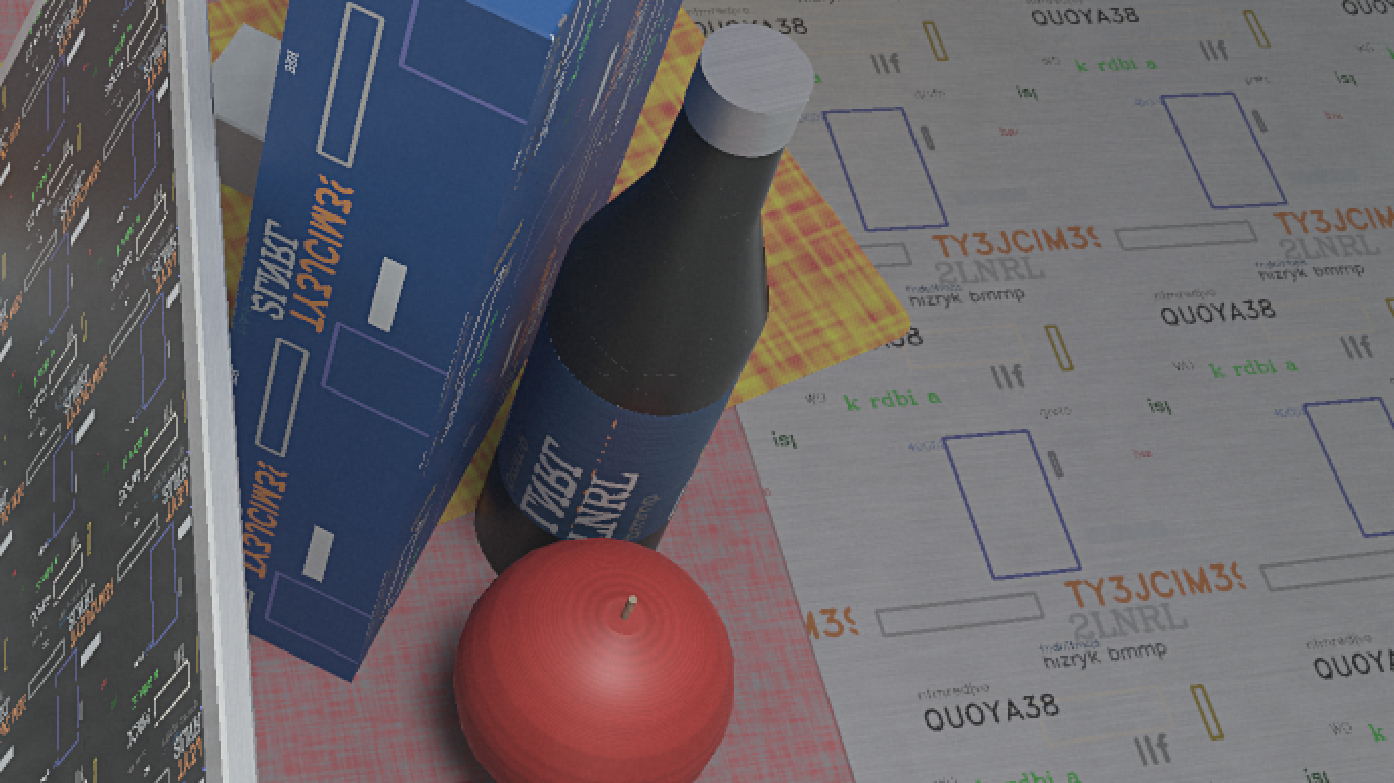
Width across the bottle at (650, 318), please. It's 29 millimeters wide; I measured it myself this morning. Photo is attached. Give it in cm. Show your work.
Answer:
Real size ≈ 2.9 cm (your figure)
No estimate is needed, so the answer is 2.9 cm.
